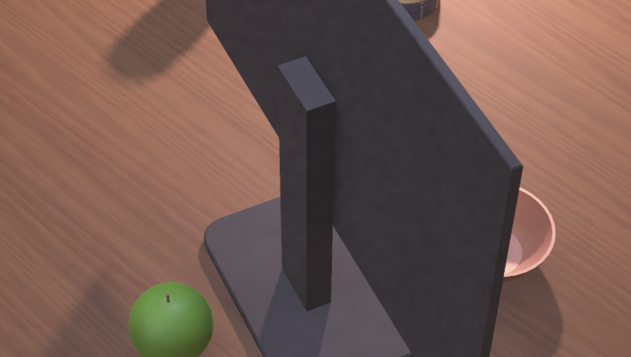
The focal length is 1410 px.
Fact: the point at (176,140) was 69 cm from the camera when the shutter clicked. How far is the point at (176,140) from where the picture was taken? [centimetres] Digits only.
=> 69
